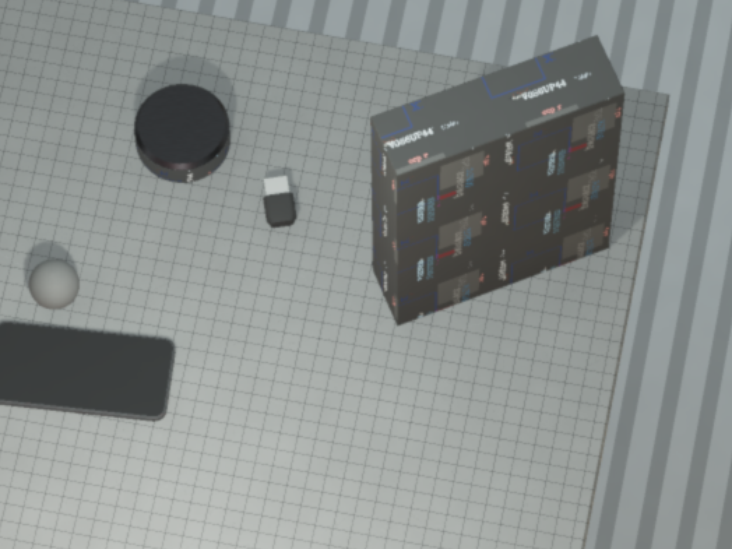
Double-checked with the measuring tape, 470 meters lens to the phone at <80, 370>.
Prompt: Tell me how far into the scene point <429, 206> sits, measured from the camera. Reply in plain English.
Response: Approximately 3.61 meters.

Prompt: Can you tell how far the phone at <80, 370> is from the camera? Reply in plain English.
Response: I think there's been a mix-up: it looks like 3.79 meters, not 470 meters.

